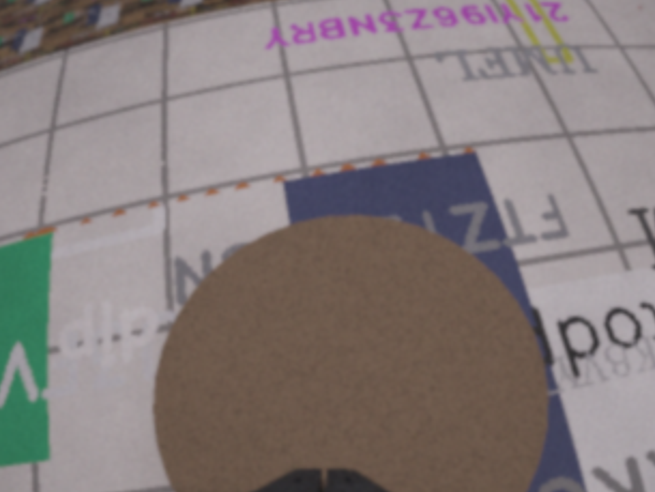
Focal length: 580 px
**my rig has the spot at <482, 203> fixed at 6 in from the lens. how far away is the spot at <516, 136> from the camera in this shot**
6 in.

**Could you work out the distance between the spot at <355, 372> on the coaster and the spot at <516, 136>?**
I get 3 in.

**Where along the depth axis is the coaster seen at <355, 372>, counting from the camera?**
Depth: 5 in.

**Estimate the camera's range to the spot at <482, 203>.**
The depth is 6 in.

